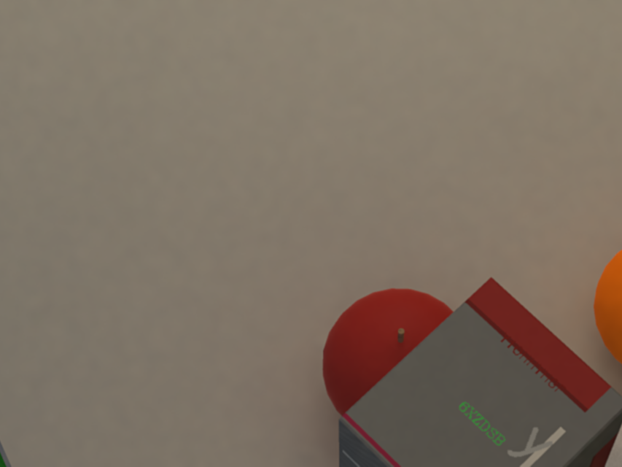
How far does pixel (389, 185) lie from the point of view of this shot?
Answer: Measured from the camera, pixel (389, 185) is 899 mm away.
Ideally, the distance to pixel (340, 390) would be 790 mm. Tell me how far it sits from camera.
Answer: The distance from the camera to pixel (340, 390) is 812 mm.
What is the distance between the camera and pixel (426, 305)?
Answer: Pixel (426, 305) has a depth from the camera of 815 mm.
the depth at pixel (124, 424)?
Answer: The camera is separated from pixel (124, 424) by 854 mm.
